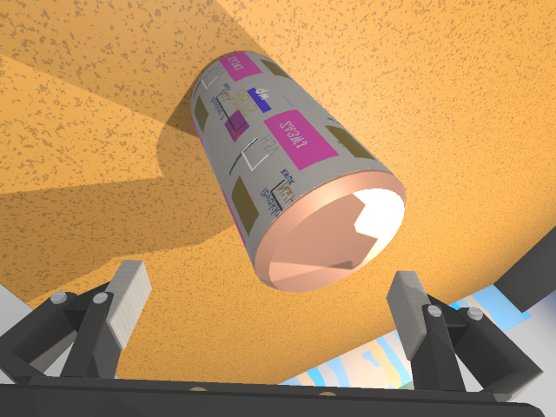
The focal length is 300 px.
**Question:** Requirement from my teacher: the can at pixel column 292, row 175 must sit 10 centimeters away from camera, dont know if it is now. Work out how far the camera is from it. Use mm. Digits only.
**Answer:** 98

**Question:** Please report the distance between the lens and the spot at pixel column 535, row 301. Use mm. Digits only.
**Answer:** 842

